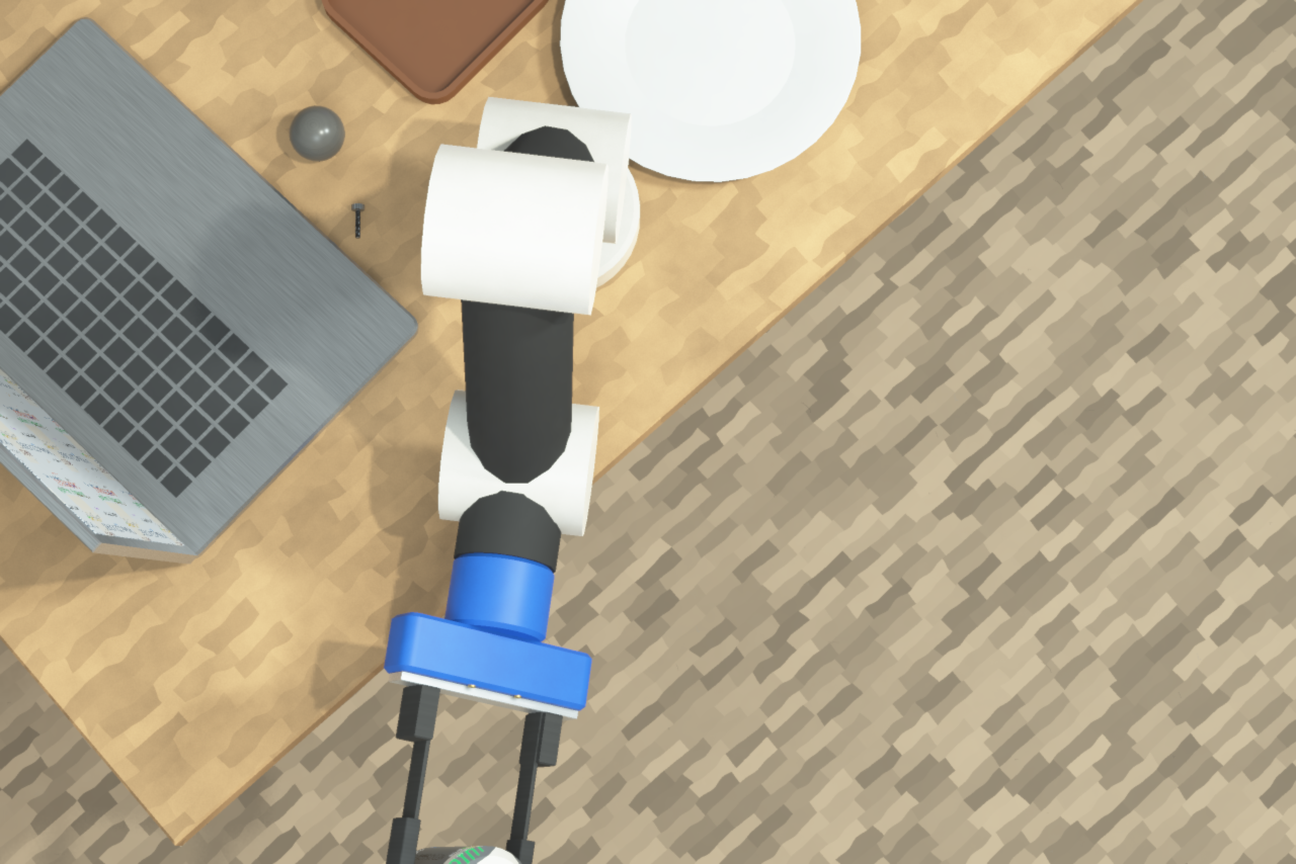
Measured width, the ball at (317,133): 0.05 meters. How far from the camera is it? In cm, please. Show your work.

Real span = 5.0 cm (from the question)
Endpoints: (292, 121), (341, 145)
Span in the image = sqrt((341 - 292)^2 + (145 - 121)^2) = 55 px
Focal length ≈ 2310 px
Depth = focal length * real span / span in the image = 2310 * 5.0 / 55 = 210.0 cm
